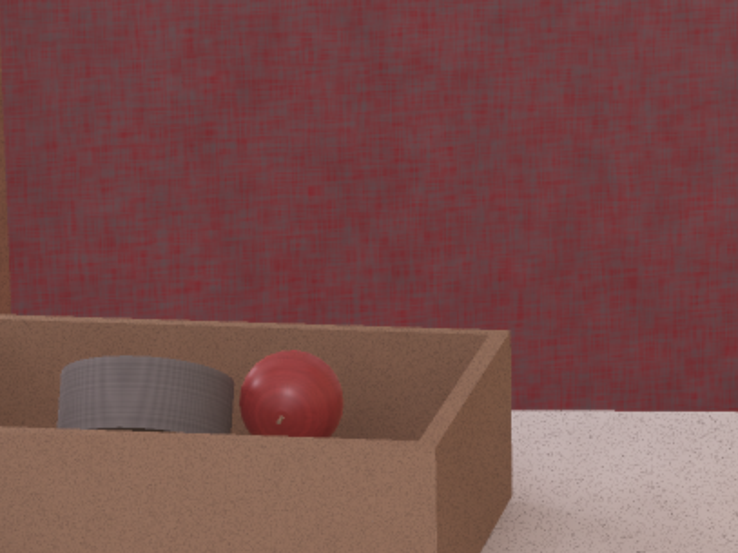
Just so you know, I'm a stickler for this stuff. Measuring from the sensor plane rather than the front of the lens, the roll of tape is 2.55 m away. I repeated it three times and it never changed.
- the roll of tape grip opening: 0.04 m
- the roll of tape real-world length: 0.1 m
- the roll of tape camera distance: 2.55 m
